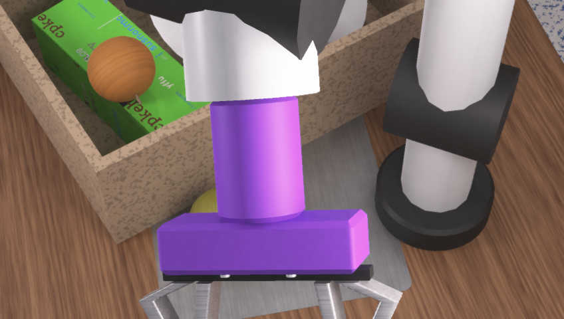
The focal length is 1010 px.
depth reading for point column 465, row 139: 0.824 m
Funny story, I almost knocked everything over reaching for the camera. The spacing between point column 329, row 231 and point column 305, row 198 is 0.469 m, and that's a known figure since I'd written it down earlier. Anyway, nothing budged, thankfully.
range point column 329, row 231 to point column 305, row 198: 0.469 m
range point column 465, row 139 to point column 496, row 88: 0.044 m
